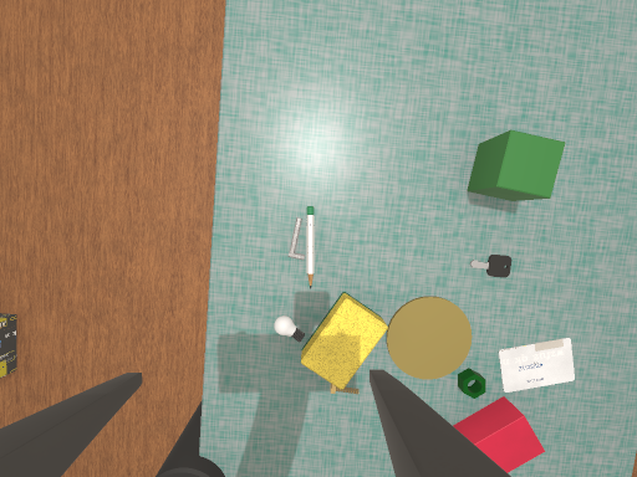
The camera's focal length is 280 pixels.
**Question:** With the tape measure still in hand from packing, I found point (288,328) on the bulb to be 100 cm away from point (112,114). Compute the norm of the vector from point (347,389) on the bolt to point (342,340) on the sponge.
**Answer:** It comes to 6.8 cm.

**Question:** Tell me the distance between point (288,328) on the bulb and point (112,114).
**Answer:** I get 100 cm.

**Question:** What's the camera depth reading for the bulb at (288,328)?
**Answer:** It's 28.1 cm away.

